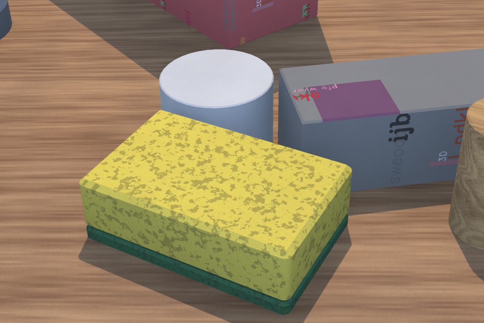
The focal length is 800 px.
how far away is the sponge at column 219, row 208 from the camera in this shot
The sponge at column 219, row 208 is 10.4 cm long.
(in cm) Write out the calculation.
Real size = 10.4 cm, as given
Opposite edges: (106, 157), (332, 247)
Apparent size = sqrt((332 - 106)^2 + (247 - 157)^2) = 243 px
Depth = focal length * real size / apparent size = 800 * 10.4 / 243 = 34.2 cm
